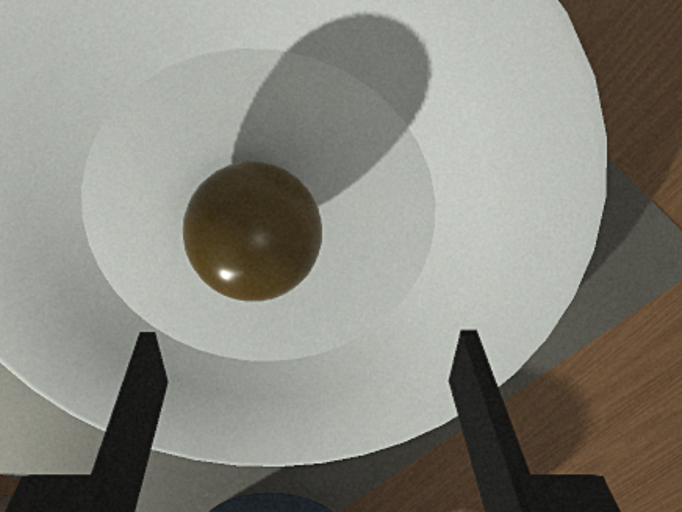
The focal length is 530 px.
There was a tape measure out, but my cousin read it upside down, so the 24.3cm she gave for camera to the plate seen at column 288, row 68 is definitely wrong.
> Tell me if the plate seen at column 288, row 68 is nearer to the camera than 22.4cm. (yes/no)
Yes.
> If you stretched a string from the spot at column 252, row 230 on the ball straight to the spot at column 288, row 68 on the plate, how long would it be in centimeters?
5.4cm.
